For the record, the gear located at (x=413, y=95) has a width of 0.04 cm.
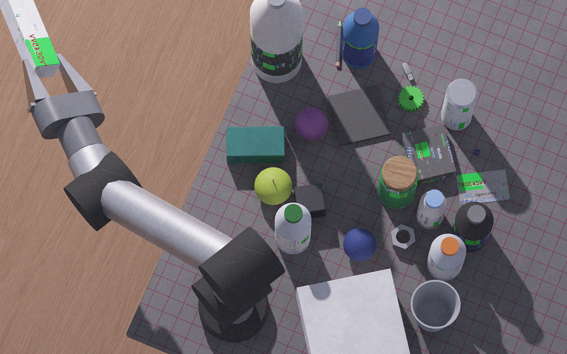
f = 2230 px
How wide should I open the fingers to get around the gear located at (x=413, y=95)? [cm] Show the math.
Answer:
0.04 cm can't be right, so I'll go by the picture.
Depth ≈ 385.2 cm
Edges: (398, 97), (423, 100)
Span in pixels = sqrt((423 - 398)^2 + (100 - 97)^2) = 25 px
Real span = depth * span in pixels / focal length = 385.2 * 25 / 2230 = 4.3 cm
